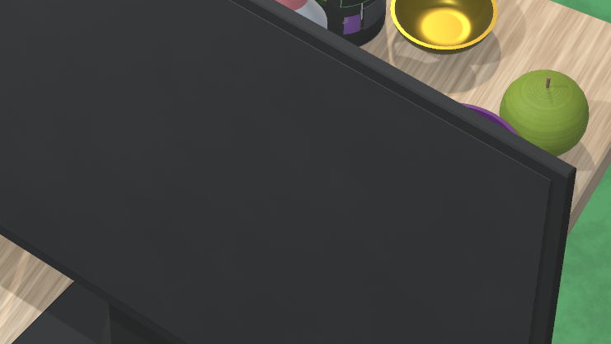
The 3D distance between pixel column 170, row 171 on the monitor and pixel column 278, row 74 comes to 0.5 feet.
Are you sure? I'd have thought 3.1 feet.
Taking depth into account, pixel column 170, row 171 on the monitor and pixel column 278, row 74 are 0.5 feet apart.
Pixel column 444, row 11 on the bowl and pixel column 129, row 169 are 1.7 feet apart.
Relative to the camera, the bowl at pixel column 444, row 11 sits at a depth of 6.6 feet.
